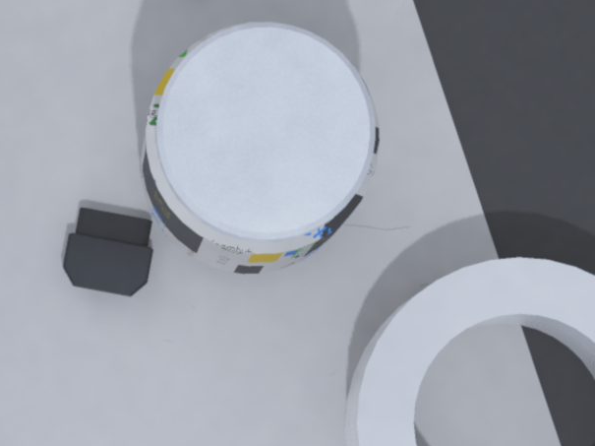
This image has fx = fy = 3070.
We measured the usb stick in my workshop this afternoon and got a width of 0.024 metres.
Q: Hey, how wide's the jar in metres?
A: 0.079 metres
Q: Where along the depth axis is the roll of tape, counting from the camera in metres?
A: 1.072 metres
